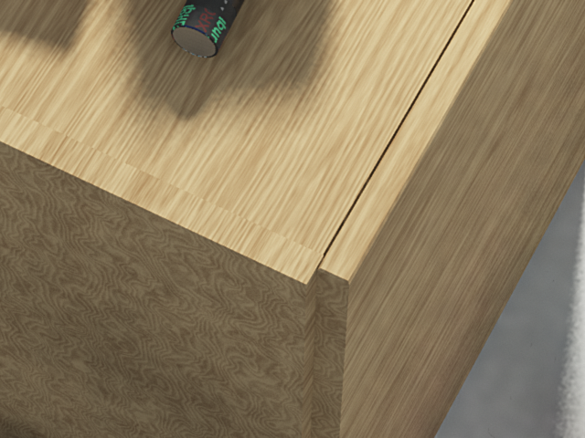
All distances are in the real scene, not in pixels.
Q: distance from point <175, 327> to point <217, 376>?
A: roughly 3.6 cm
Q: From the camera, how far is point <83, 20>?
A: Looks like 102.7 cm.
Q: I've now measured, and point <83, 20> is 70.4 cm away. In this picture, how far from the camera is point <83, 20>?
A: That's 70.4 cm.
